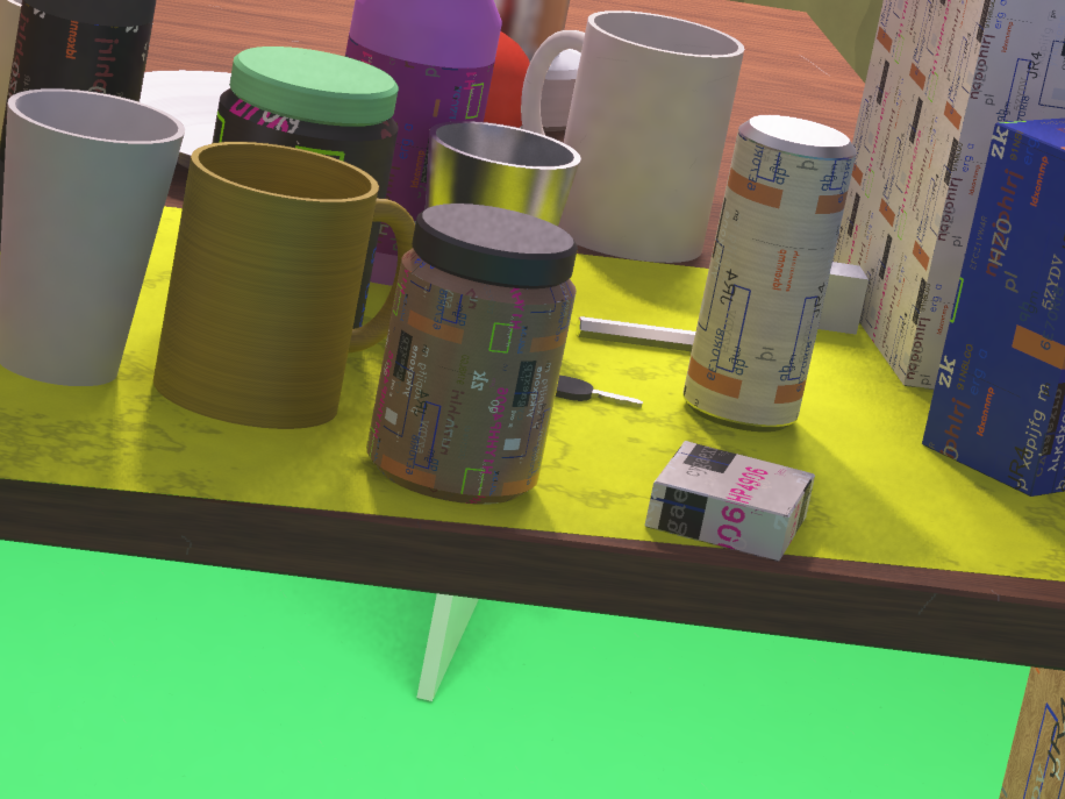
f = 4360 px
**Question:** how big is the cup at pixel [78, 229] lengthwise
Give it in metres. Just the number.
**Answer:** 0.13

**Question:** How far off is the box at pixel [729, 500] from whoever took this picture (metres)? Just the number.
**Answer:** 1.79

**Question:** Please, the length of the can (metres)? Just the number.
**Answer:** 0.14

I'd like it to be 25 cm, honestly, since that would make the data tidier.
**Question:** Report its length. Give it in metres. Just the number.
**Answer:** 0.14

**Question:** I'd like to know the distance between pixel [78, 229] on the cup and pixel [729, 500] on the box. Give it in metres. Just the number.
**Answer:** 0.29

